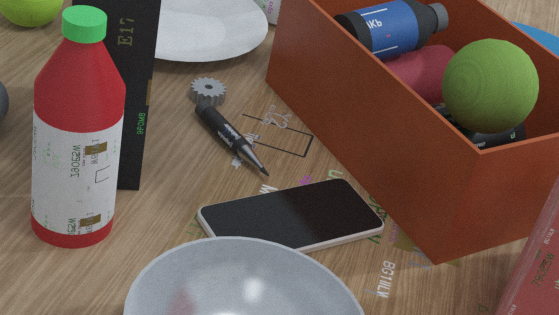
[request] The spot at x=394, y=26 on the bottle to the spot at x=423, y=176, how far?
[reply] 179 mm.
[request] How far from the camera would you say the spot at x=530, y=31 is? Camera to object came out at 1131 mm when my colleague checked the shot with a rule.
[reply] 1131 mm.
